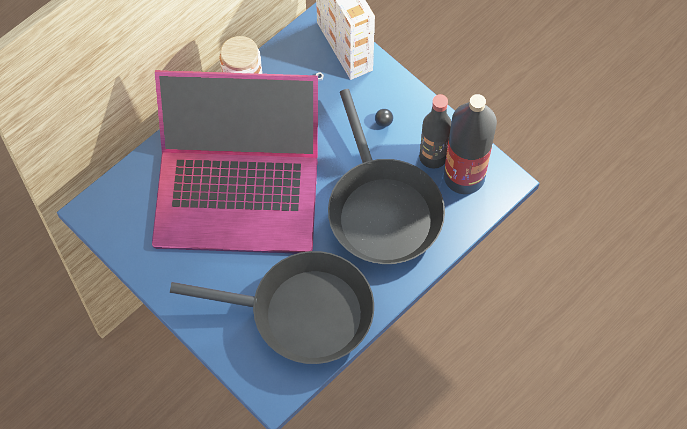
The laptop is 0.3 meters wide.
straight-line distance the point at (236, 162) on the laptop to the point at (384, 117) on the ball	0.3 meters
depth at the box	2.5 meters
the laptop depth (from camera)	2.5 meters
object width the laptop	0.3 meters
